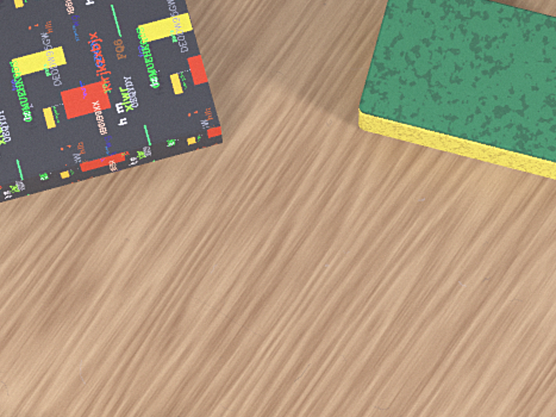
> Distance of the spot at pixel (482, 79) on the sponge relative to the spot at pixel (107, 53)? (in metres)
around 0.19m
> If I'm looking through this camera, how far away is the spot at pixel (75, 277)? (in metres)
around 1.38m
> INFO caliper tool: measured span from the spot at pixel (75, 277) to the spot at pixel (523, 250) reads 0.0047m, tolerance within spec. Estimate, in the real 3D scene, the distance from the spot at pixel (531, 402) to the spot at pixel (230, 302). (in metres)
around 0.16m
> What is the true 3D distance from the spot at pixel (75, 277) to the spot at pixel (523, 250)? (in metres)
Roughly 0.22m. The 0.0047m figure must have the wrong number or unit.
